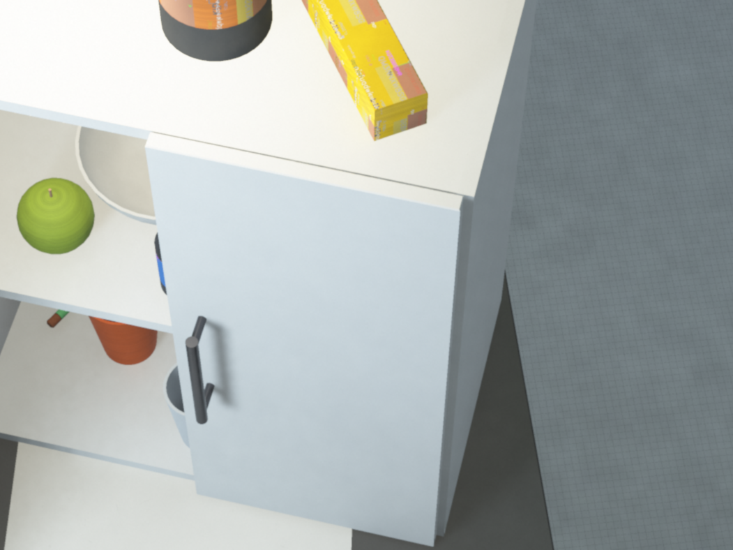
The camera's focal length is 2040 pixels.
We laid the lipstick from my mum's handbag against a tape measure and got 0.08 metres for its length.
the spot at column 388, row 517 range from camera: 1.99 metres
